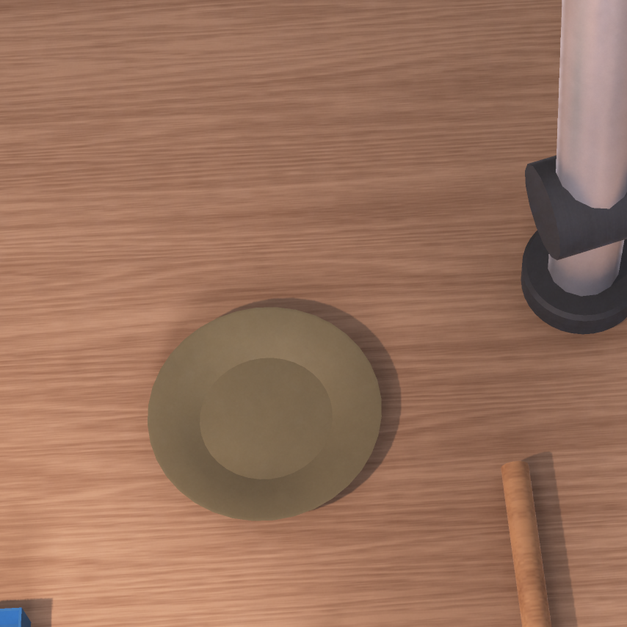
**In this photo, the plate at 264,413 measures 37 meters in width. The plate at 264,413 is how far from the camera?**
1.69 meters

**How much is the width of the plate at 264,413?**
That 37 meters doesn't fit this picture. I'd estimate 0.21 meters.

